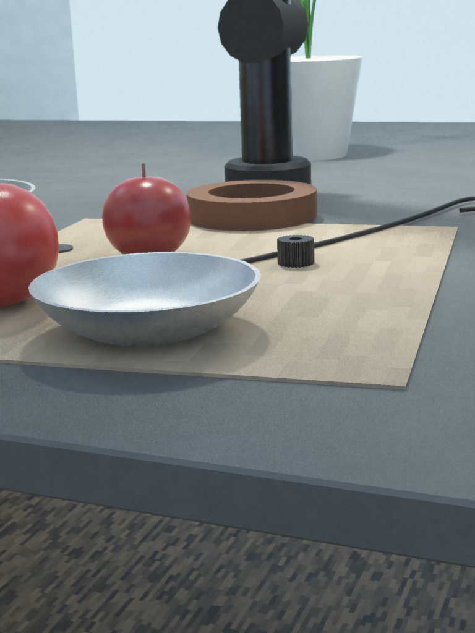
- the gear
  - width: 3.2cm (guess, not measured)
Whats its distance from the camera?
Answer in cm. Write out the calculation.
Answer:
True span ≈ 2.6 cm
Edges: (277, 251), (313, 251)
Apparent span = 313 - 277 = 36 px
Focal length ≈ 990 px
Depth = focal length · true span / apparent span = 990 · 2.6 / 36 = 71.5 cm
